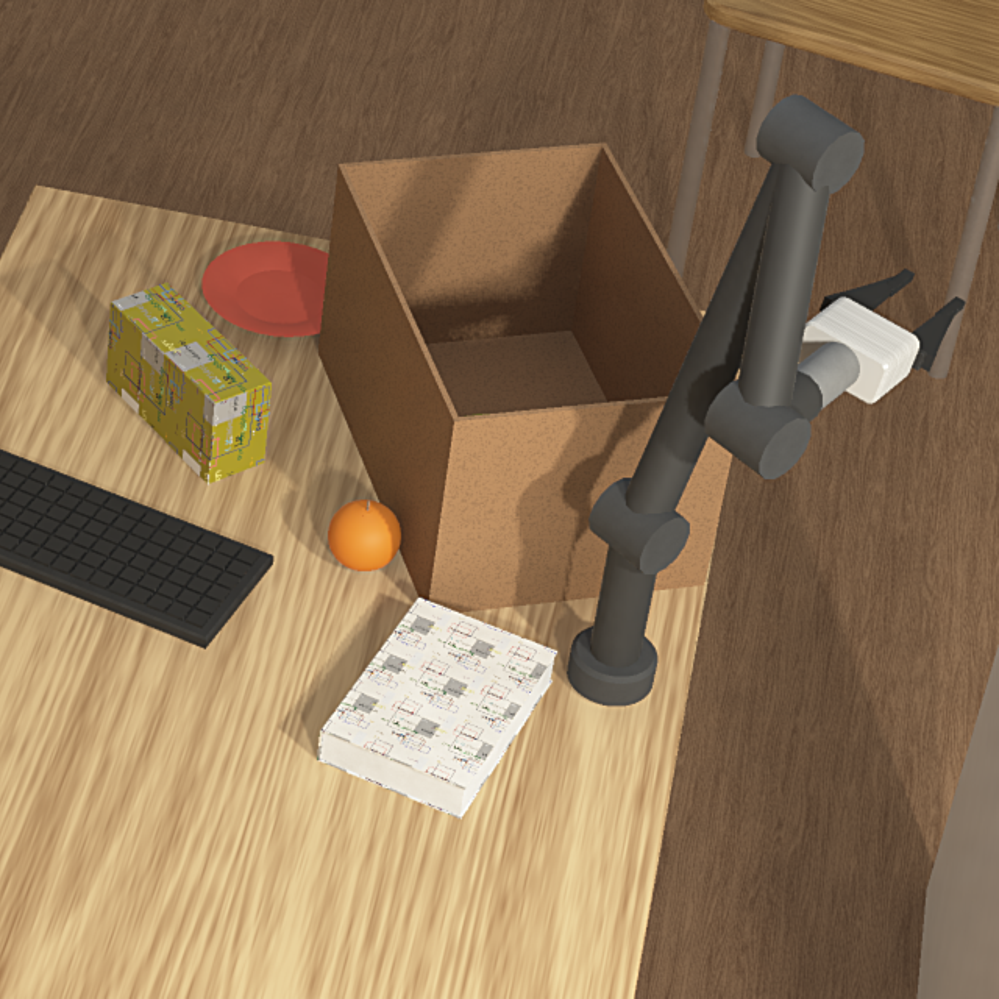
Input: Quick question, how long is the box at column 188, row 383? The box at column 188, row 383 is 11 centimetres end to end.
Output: 11 centimetres
